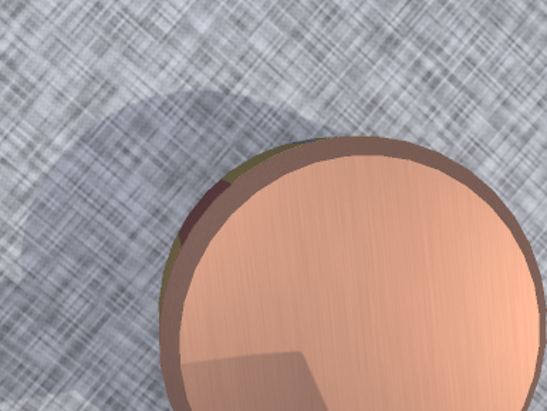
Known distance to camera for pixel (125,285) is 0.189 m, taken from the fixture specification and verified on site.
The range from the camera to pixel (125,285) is 0.189 m.
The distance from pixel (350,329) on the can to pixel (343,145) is 0.041 m.
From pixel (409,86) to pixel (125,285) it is 0.096 m.
